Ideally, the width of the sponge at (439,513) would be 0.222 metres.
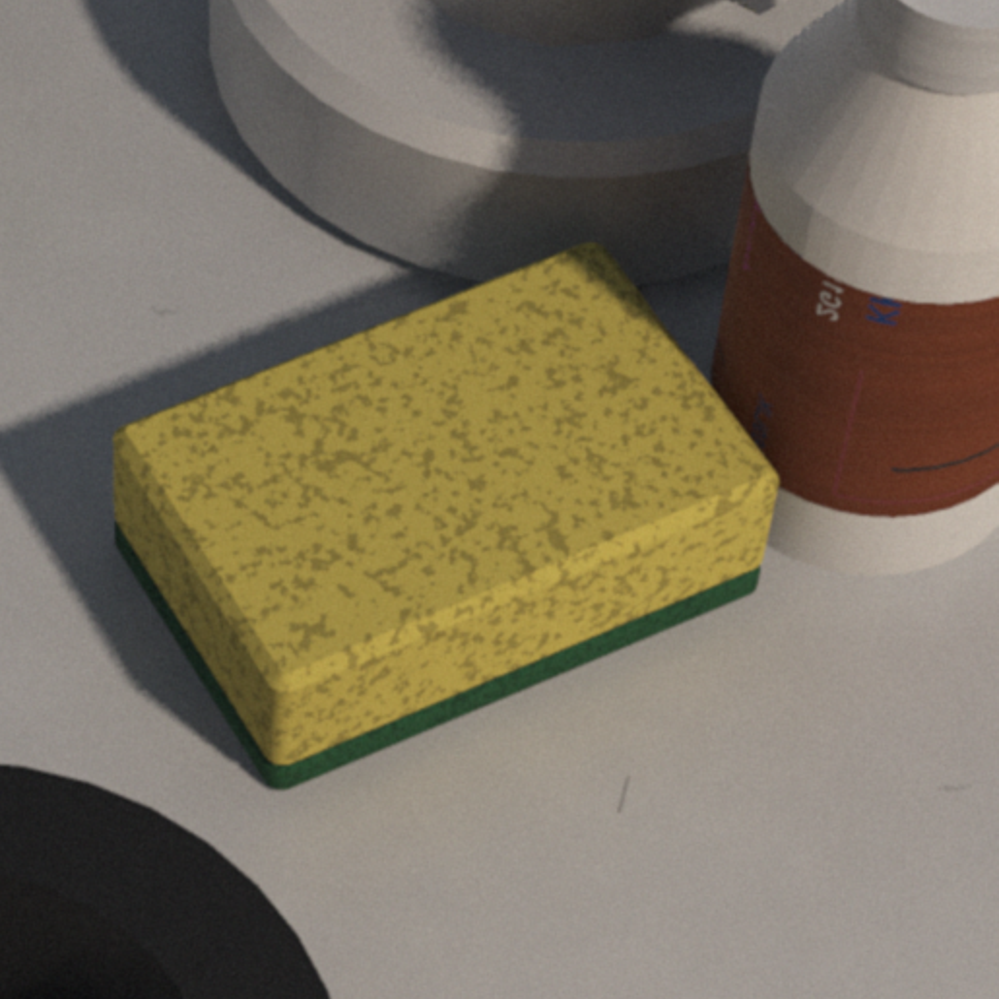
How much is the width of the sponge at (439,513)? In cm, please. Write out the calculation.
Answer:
Distance ≈ 62.8 cm
Edge pixels: (370, 329), (521, 688)
Apparent span = sqrt((521 - 370)^2 + (688 - 329)^2) = 389 px
Focal length ≈ 3990 px
Physical span = distance * apparent span / focal length = 62.8 * 389 / 3990 = 6.1 cm
